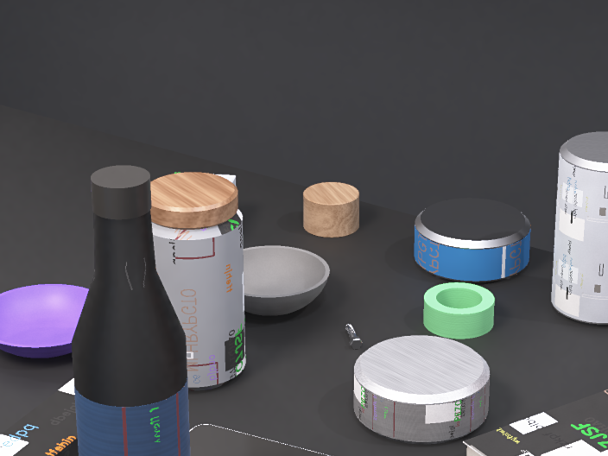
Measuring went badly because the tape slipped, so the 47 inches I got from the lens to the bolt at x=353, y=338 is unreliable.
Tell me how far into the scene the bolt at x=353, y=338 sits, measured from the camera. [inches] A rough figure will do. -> About 49 inches from the camera.
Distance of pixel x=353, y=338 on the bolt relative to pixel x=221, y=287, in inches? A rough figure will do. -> 5 inches
